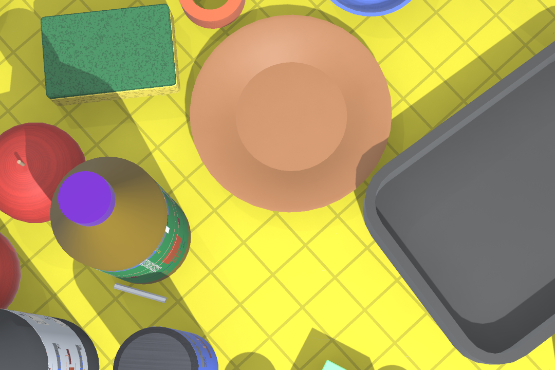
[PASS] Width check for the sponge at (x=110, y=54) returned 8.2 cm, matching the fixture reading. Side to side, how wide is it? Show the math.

Physical span ≈ 8.2 cm (your figure)
So the width is 8.2 cm.
